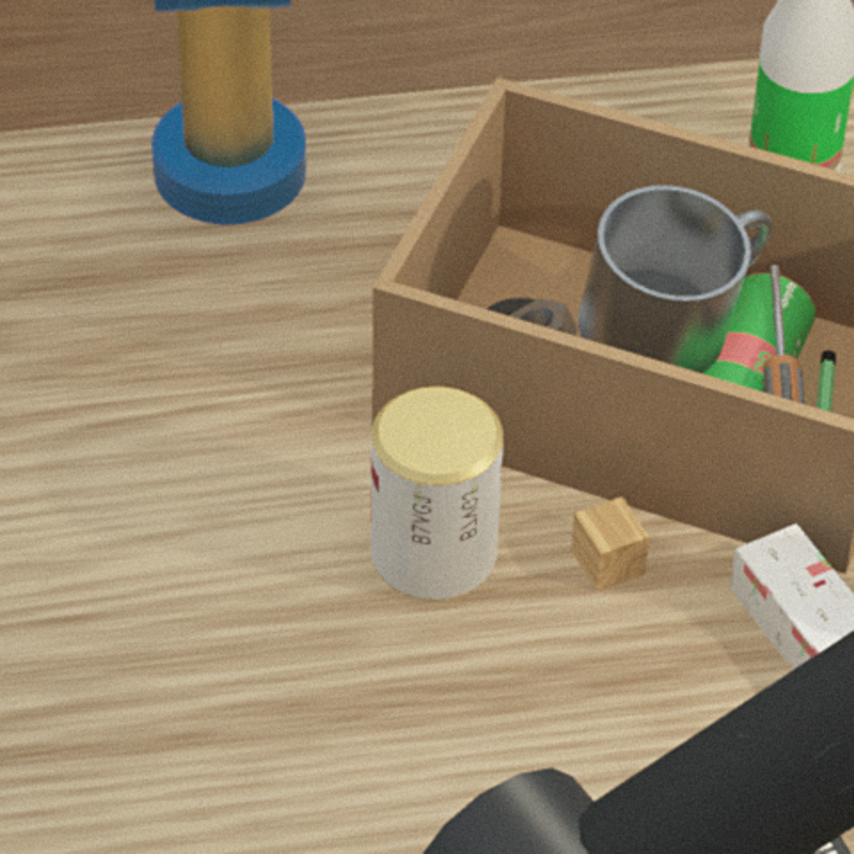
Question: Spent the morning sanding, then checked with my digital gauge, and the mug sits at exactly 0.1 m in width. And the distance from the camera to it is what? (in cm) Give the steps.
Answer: True size = 10.0 cm, as given
Edge pixels: (593, 251), (739, 295)
Apparent size = sqrt((739 - 593)**2 + (295 - 251)**2) = 152 px
Focal length ~ 3070 px
Distance = focal length * true size / apparent size = 3070 * 10.0 / 152 = 202.0 cm
